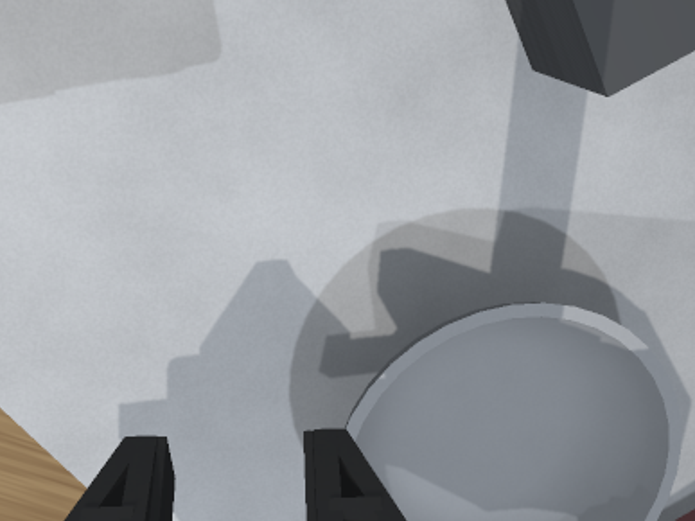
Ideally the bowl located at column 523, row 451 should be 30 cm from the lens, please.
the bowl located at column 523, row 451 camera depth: 23 cm
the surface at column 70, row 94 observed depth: 19 cm
